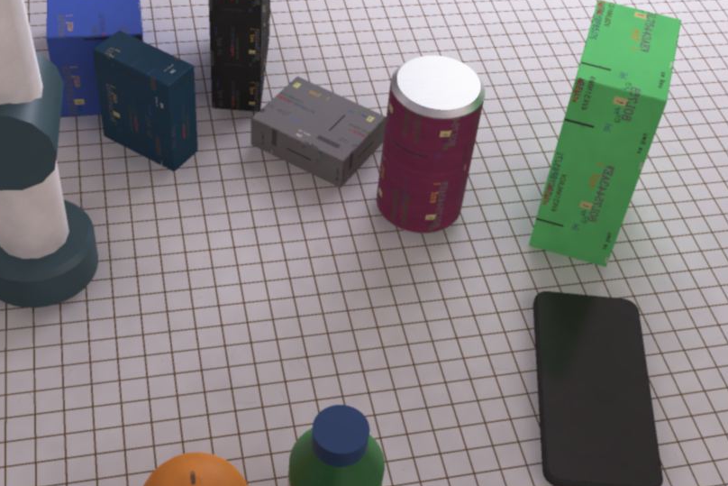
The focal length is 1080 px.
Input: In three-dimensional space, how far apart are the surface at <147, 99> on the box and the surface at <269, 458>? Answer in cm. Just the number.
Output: 28.8
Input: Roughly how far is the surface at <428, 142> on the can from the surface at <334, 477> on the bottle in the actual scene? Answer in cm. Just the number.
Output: 26.8
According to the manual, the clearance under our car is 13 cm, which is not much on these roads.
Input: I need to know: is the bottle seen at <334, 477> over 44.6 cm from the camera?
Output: yep
